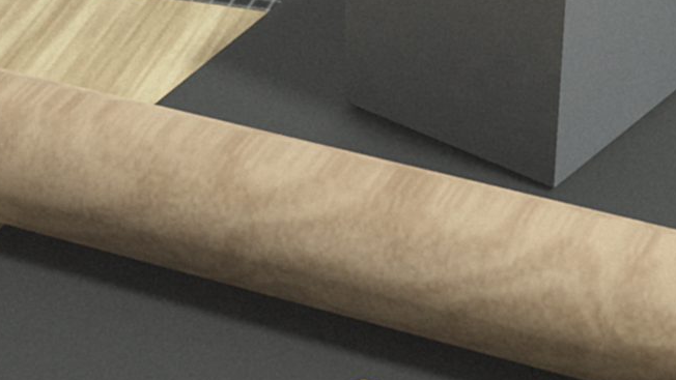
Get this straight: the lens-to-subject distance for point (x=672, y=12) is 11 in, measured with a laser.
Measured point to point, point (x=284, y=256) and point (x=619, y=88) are 2 in apart.
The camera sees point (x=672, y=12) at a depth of 11 in.
